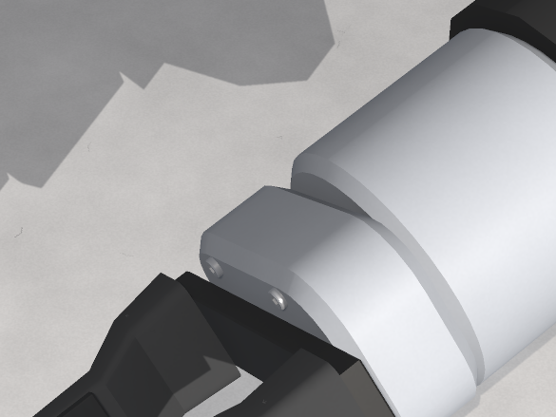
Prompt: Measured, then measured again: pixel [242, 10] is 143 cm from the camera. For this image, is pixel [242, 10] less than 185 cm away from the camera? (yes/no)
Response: yes

